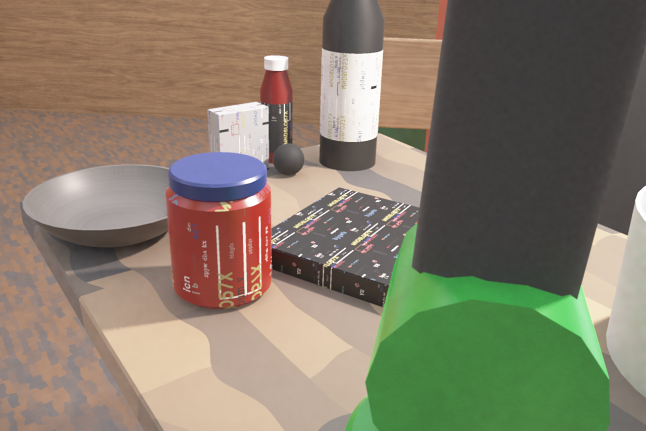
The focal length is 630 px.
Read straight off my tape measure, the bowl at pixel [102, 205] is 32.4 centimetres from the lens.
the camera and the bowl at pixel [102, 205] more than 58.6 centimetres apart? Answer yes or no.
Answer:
No.
